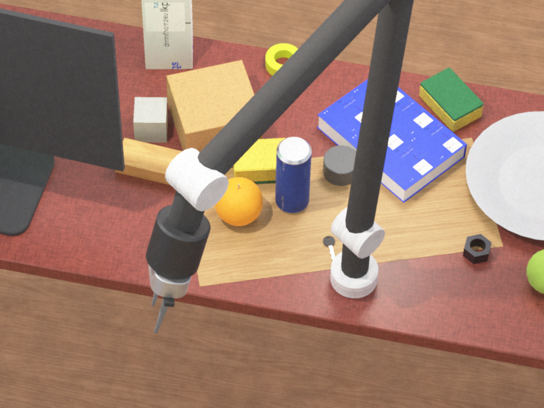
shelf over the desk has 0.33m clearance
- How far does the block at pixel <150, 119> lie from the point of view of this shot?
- approximately 3.09m
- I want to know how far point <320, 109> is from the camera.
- approximately 3.17m
